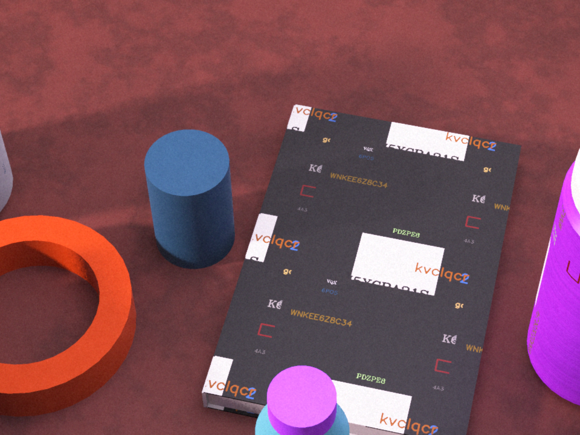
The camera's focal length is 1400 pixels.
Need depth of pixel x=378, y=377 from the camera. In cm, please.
Approximately 70.7 cm.
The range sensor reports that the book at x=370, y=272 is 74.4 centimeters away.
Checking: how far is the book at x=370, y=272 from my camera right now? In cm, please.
Depth: 74.4 cm.
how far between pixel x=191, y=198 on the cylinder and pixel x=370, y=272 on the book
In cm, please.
It comes to 10.5 cm.
